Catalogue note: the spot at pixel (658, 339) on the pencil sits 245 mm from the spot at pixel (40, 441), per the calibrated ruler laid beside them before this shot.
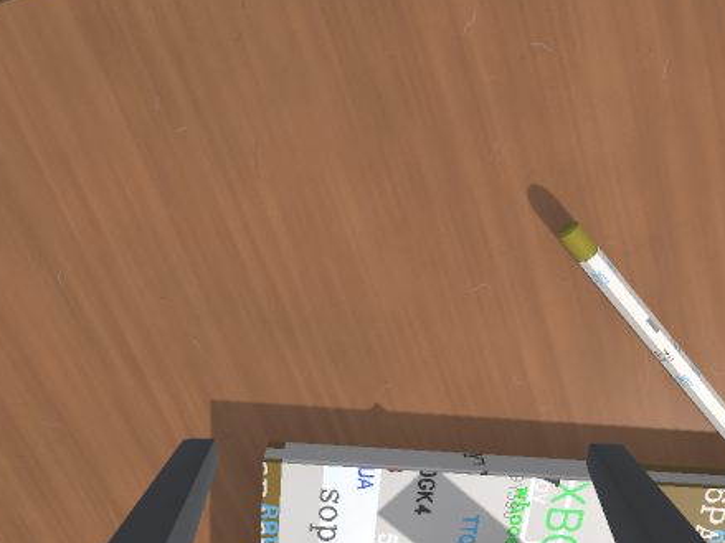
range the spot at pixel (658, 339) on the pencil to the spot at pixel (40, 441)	245 mm
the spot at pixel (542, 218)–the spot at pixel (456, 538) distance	133 mm
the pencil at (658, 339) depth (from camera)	226 mm
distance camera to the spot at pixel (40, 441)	246 mm
